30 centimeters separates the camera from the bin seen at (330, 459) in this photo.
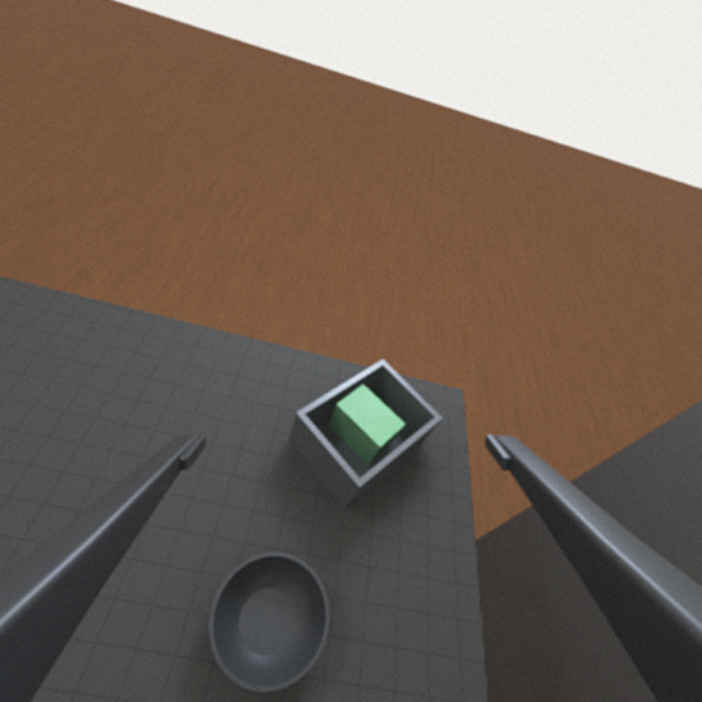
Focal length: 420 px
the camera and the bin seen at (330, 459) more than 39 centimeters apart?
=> no
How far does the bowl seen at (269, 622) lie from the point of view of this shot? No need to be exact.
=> 26 centimeters
